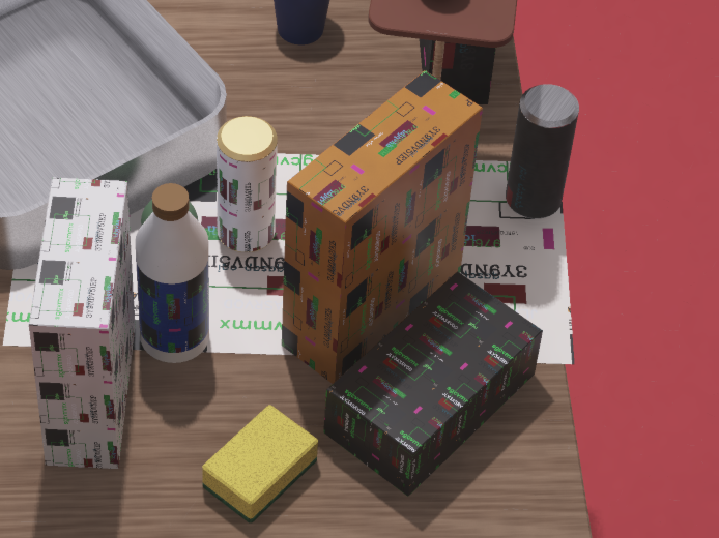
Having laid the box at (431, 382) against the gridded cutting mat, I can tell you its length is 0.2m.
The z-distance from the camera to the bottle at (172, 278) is 1.9m.
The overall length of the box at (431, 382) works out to 0.2m.
